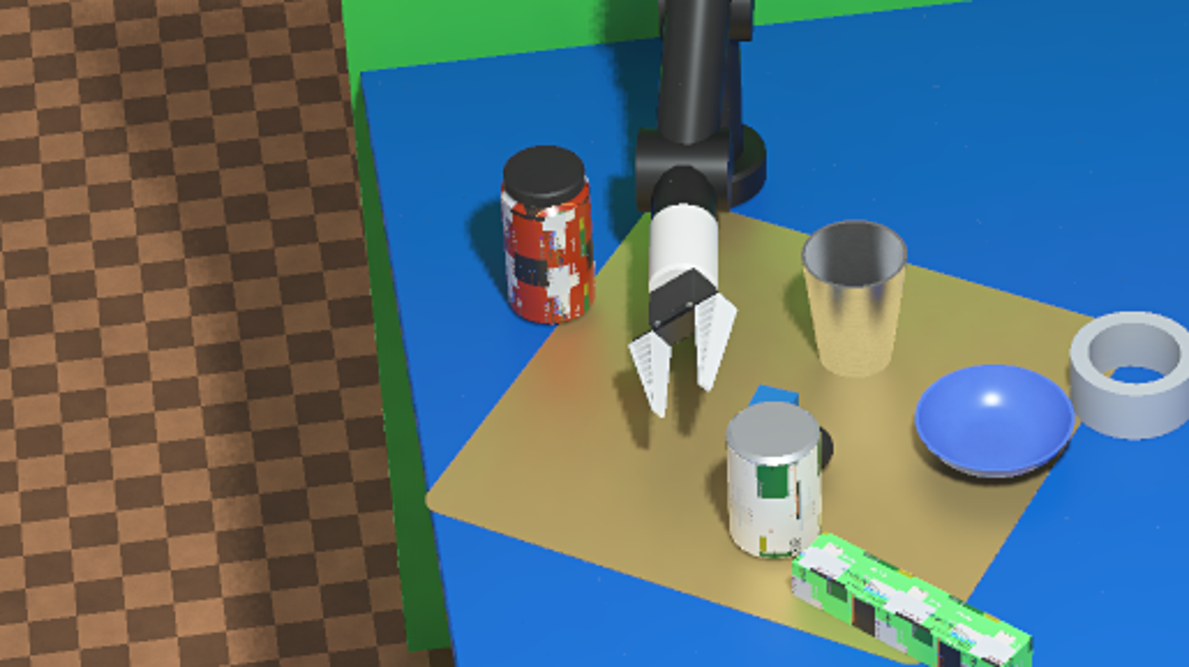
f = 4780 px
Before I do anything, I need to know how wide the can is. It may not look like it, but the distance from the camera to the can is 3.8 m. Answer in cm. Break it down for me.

Depth ≈ 380.0 cm (as stated)
Edges: (728, 480), (820, 480)
Apparent size = 820 − 728 = 92 px
Real size = depth × apparent size / focal length = 380.0 × 92 / 4780 = 7.3 cm
